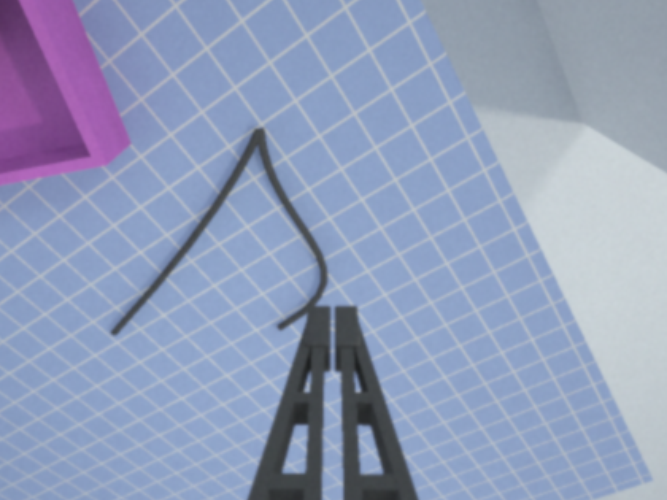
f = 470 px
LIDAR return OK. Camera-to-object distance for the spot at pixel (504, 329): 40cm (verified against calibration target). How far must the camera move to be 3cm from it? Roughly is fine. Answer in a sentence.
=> That comes to 37cm.
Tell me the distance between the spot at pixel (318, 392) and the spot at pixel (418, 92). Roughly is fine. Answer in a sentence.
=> The straight-line distance between the spot at pixel (318, 392) and the spot at pixel (418, 92) is 25cm.
